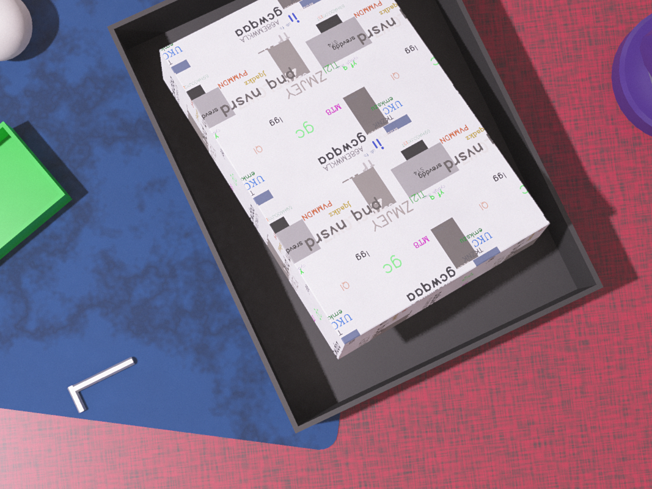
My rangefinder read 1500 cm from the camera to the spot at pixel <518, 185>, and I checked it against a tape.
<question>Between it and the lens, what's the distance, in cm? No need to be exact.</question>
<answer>Roughly 96 cm. The 1500 cm figure must have the wrong number or unit.</answer>
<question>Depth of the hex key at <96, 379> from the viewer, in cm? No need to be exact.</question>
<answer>106 cm.</answer>
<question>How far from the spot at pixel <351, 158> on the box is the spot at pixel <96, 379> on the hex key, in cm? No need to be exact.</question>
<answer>33 cm.</answer>
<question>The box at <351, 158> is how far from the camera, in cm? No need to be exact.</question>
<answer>96 cm.</answer>
